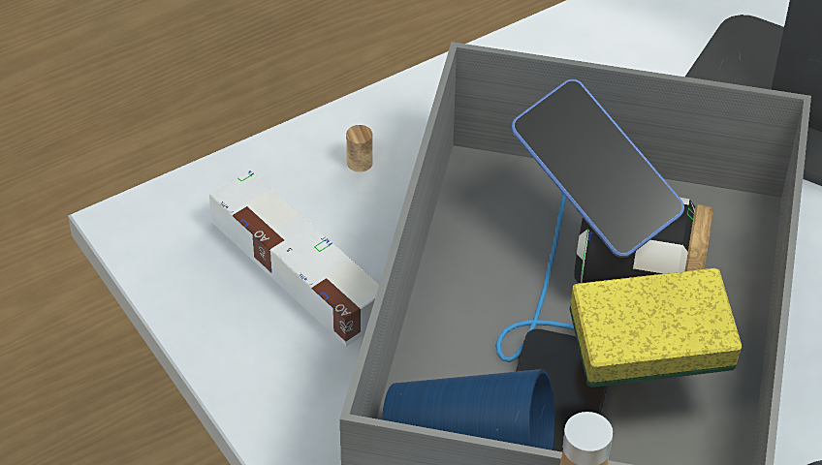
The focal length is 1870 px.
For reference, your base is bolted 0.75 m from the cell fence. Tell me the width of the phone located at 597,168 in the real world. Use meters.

Approximately 0.07 m.

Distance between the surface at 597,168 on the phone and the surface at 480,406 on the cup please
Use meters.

Approximately 0.24 m.

